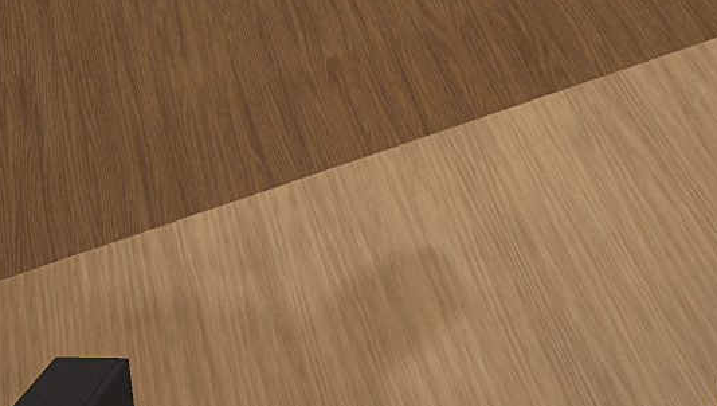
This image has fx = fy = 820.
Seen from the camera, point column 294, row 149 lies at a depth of 143 cm.
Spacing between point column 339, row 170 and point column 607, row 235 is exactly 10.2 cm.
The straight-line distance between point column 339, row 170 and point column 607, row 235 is 10.2 cm.
